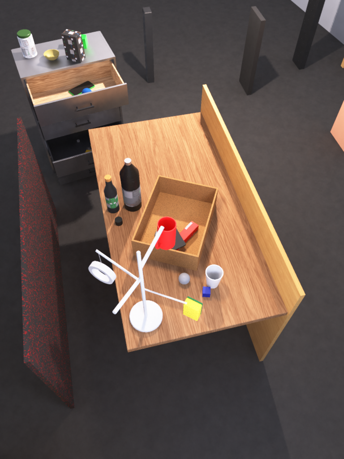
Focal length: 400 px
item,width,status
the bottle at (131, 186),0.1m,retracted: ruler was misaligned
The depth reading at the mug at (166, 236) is 1.39m.
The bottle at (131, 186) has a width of 0.08m.
